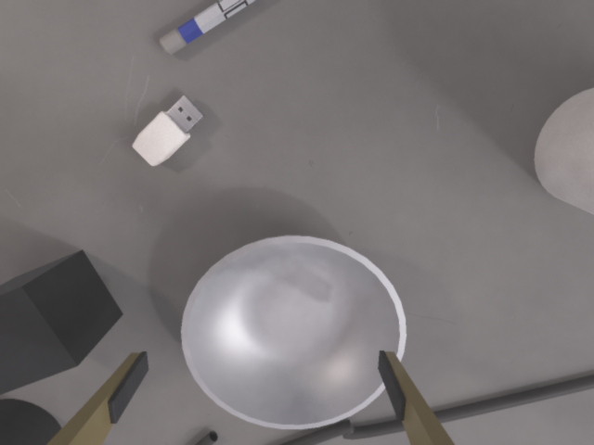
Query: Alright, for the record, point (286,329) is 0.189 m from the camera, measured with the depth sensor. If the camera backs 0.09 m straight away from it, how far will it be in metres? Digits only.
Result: 0.279
